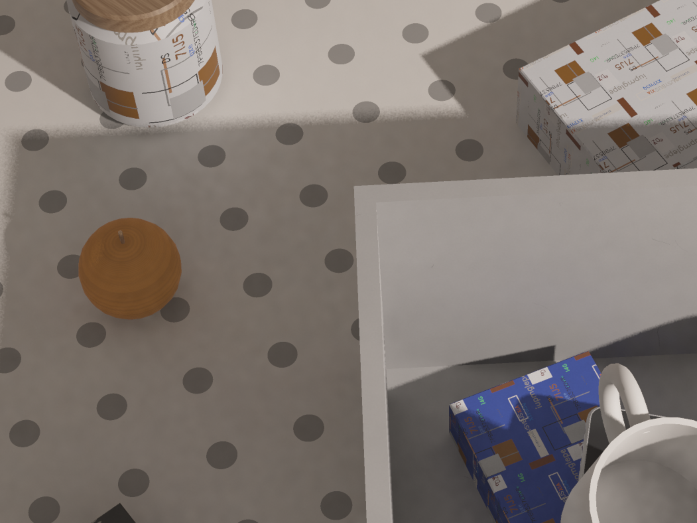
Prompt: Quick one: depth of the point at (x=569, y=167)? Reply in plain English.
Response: 1076 millimetres.

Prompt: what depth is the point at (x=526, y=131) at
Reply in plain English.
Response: Estimated at 1112 millimetres.

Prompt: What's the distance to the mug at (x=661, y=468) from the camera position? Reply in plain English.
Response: Estimated at 870 millimetres.

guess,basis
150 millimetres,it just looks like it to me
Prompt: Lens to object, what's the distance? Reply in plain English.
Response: Around 870 millimetres.

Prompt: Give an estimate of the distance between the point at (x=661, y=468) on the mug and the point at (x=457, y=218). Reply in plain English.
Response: About 162 millimetres.

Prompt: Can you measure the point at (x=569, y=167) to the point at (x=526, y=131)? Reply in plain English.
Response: ~49 millimetres

